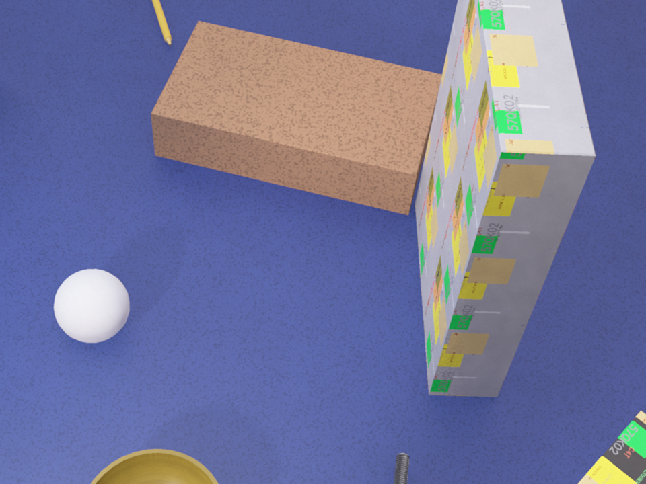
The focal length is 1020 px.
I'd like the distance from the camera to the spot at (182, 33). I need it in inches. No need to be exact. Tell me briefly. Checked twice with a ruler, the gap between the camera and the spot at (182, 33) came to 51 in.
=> The camera is separated from the spot at (182, 33) by 51 in.
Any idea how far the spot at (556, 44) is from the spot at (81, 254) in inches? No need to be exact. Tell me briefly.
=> Between the spot at (556, 44) and the spot at (81, 254), the distance is 22 in.
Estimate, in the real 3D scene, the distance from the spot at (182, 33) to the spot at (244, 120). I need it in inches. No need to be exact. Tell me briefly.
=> The Euclidean distance from the spot at (182, 33) to the spot at (244, 120) measures 10 in.
